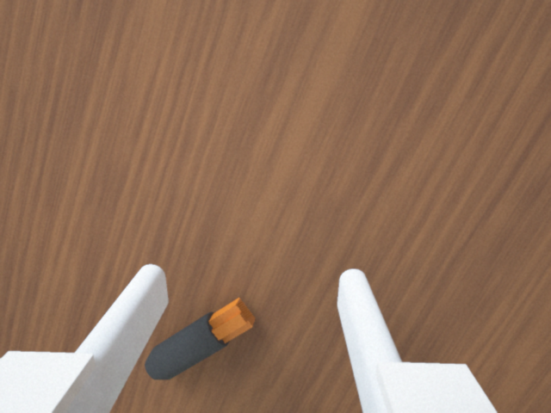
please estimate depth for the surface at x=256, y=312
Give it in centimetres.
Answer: roughly 14.4 centimetres
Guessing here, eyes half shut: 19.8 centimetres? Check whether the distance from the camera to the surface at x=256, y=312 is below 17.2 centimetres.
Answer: yes
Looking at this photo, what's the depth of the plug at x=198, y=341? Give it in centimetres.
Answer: roughly 13.5 centimetres
